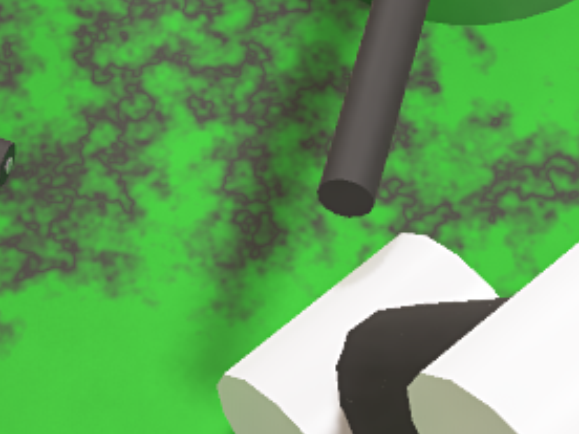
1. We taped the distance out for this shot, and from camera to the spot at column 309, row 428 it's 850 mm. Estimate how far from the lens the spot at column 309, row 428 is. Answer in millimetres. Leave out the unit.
850
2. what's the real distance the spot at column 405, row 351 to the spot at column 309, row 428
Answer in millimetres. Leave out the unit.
59
